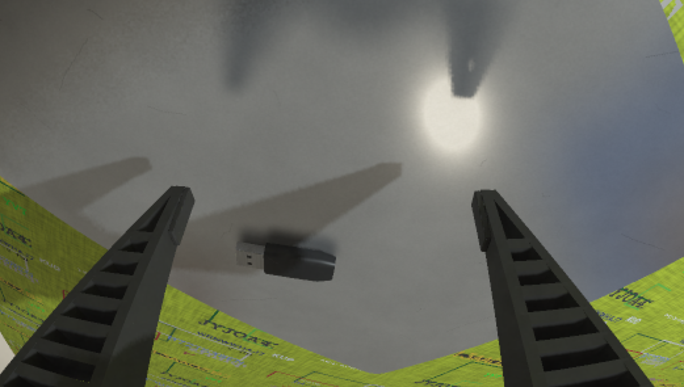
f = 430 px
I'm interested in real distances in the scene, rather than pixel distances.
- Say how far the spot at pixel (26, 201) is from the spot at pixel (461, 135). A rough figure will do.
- My estimate is 20 centimeters.
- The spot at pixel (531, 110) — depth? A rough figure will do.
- Estimated at 12 centimeters.
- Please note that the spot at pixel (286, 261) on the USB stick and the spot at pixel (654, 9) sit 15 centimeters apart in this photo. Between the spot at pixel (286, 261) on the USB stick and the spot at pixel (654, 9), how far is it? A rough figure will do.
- 15 centimeters, as you mentioned.
